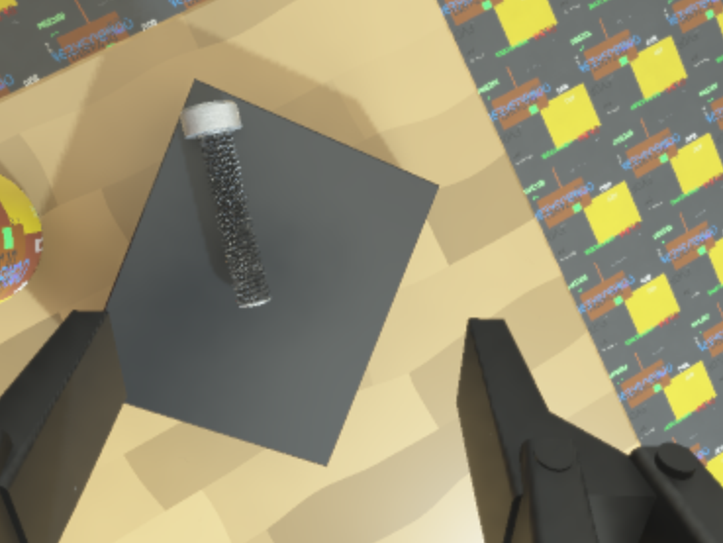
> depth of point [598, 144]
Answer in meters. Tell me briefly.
The camera sees point [598, 144] at a depth of 1.131 metres.
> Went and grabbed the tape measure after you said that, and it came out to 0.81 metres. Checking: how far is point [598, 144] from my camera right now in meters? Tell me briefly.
The range from the camera to point [598, 144] is 0.81 metres.
